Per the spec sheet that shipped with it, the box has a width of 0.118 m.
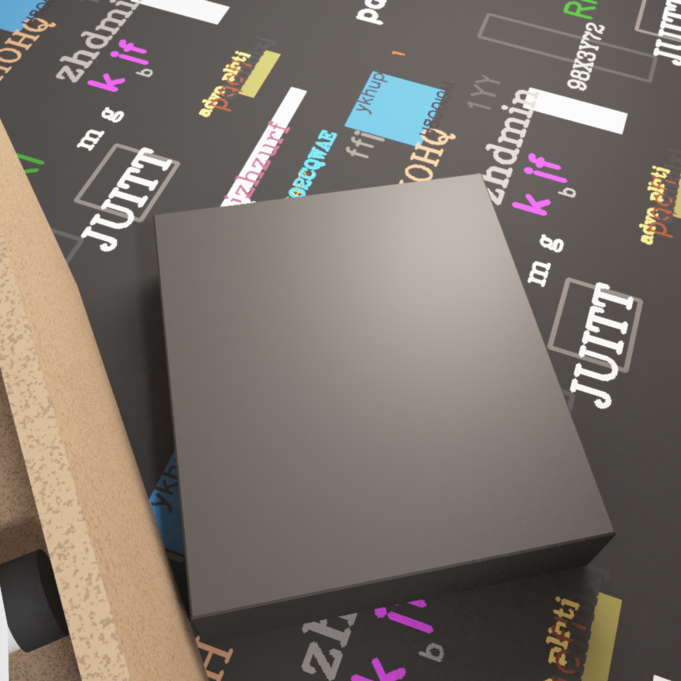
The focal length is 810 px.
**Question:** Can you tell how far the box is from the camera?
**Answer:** Around 0.243 m.

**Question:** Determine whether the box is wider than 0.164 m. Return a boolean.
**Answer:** False

